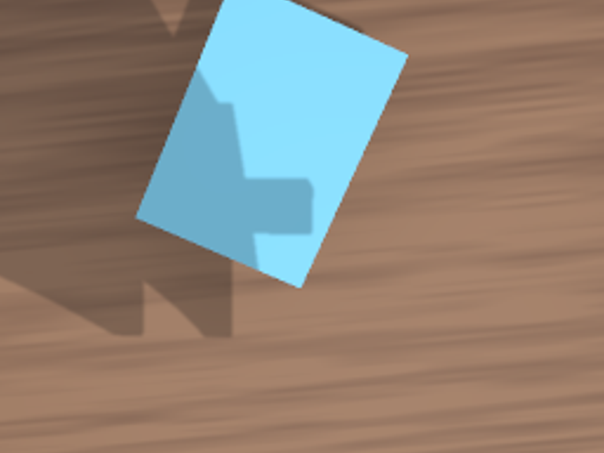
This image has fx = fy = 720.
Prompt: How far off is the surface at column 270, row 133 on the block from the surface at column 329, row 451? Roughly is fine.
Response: about 4 in

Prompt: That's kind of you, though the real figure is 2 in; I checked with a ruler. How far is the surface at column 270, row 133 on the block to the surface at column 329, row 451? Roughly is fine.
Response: 2 in

